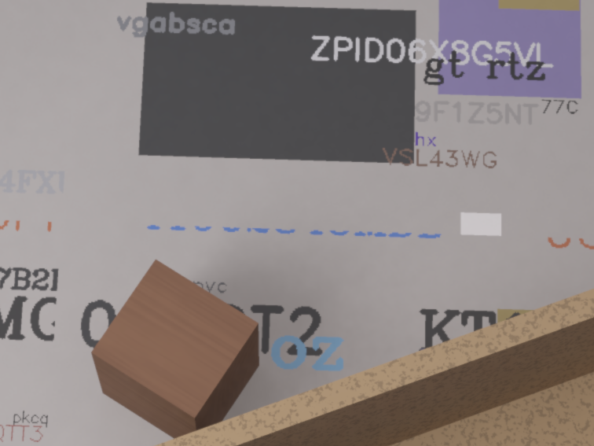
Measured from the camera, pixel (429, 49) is 28.1 inches away.
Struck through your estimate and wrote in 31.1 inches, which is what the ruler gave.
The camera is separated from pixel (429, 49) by 31.1 inches.
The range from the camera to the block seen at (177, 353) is 27.6 inches.
